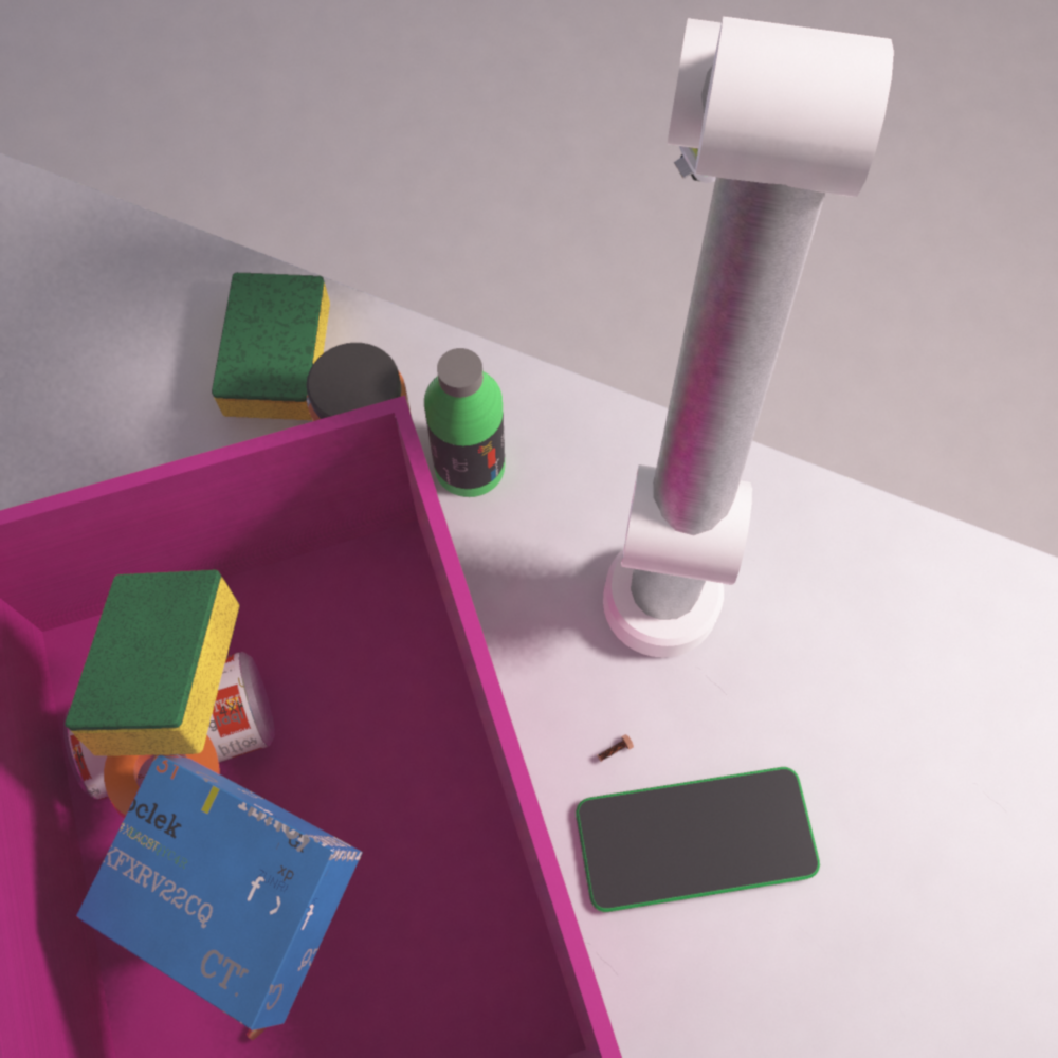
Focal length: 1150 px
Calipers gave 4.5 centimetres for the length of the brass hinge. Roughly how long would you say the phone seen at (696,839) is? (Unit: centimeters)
15.4 cm

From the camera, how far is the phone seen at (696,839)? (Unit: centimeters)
76.7 cm

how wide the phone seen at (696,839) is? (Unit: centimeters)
7.3 cm

